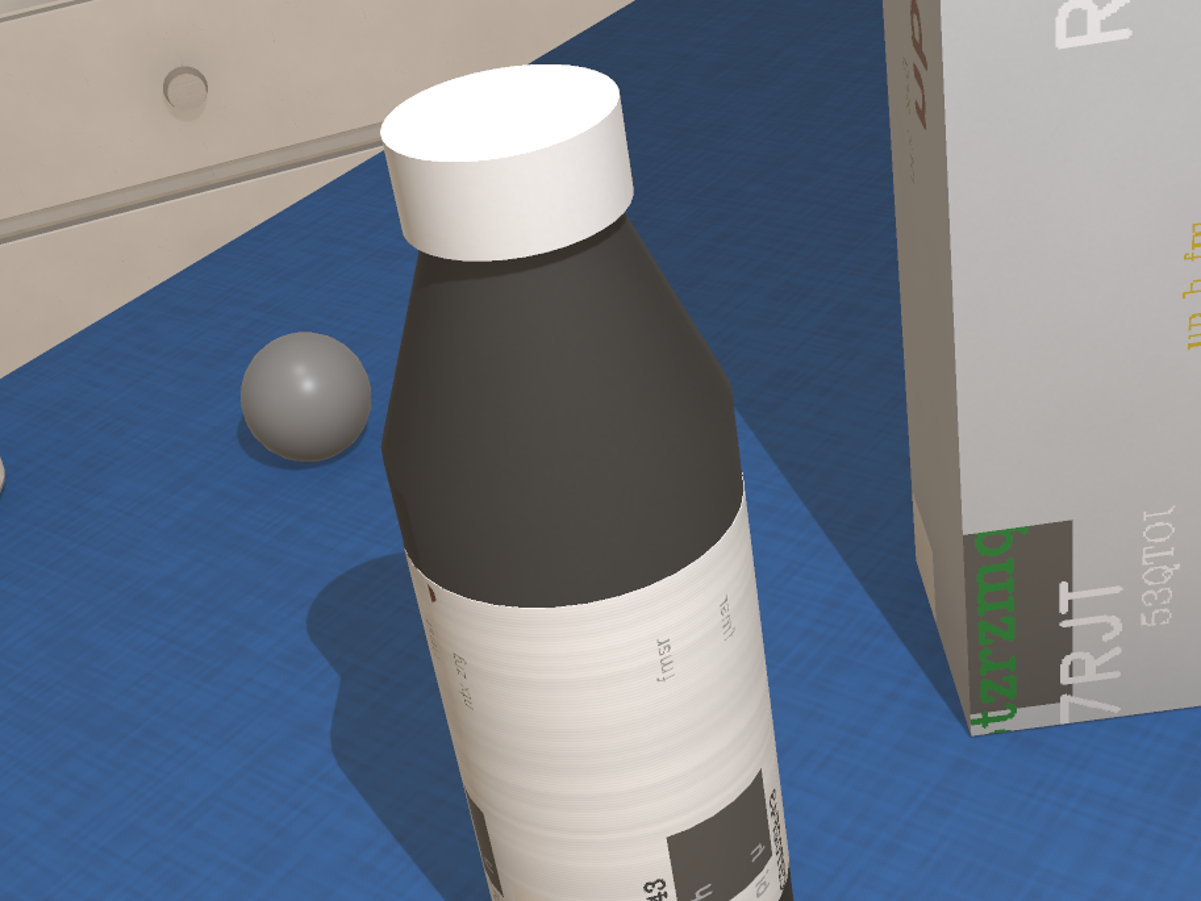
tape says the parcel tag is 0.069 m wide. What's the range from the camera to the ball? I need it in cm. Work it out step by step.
Physical size: about 3.0 cm
Endpoints: (241, 396), (370, 396)
Size in pixels = 370 - 241 = 129 px
Focal length: about 1850 px
Depth = focal length * physical size / size in pixels = 1850 * 3.0 / 129 = 43.0 cm
